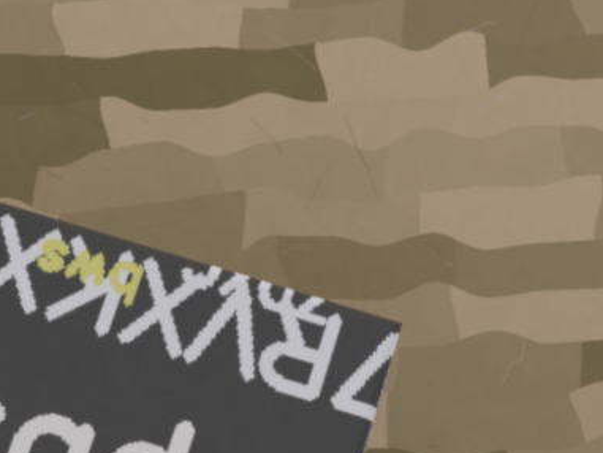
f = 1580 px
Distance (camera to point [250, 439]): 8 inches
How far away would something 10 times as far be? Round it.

80 inches

